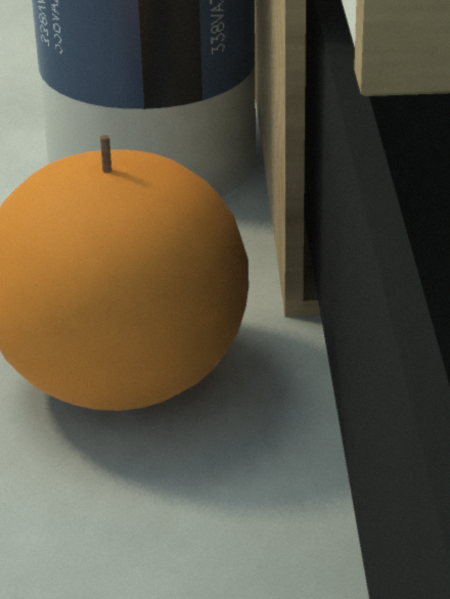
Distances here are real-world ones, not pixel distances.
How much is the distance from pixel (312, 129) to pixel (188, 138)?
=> Around 6.3cm
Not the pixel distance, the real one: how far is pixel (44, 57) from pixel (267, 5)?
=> Around 7.9cm
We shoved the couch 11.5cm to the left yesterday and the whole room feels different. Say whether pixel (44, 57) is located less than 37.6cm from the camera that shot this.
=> No
